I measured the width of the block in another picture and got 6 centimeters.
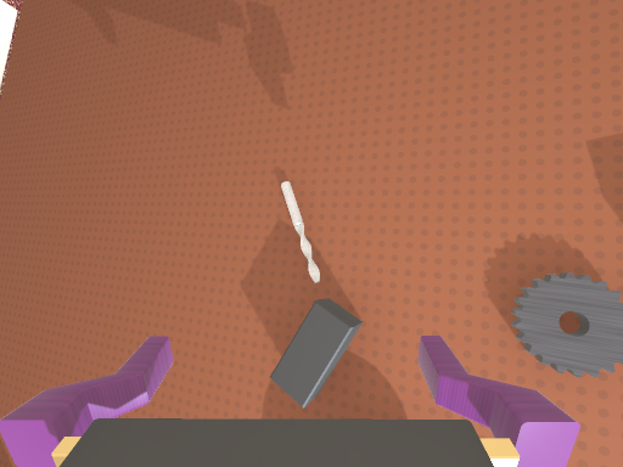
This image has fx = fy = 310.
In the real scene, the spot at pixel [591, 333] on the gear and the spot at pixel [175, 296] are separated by 30 centimeters, point to point.
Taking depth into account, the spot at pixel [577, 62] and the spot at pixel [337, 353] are 24 centimeters apart.
